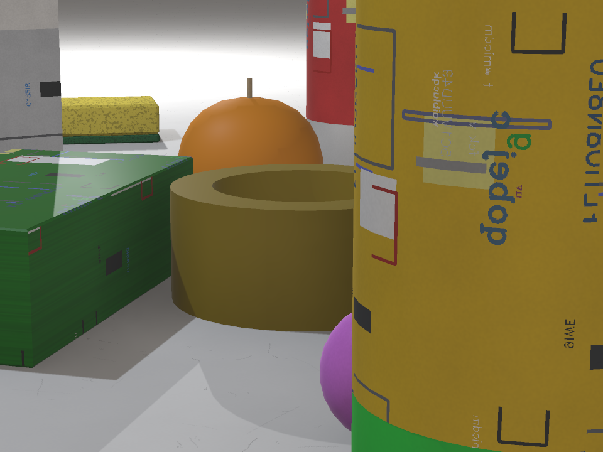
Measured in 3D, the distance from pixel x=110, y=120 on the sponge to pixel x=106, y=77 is 52.8cm.
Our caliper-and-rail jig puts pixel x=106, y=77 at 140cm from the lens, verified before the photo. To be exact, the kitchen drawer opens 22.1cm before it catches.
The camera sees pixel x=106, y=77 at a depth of 140cm.
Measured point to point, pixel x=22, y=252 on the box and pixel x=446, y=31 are 21.3cm apart.
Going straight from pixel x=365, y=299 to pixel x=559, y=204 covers 5.1cm.
